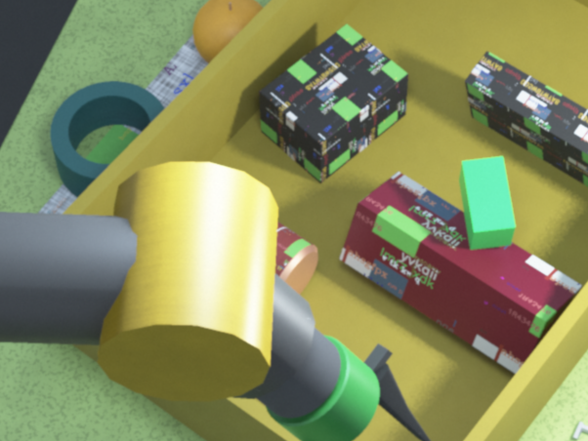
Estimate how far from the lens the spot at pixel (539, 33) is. 1733 millimetres
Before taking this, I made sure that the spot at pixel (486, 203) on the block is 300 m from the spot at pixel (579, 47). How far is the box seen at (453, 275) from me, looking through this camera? 1505 millimetres
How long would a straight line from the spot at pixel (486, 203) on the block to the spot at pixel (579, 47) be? That 300 m doesn't fit this picture. I'd estimate 304 millimetres.
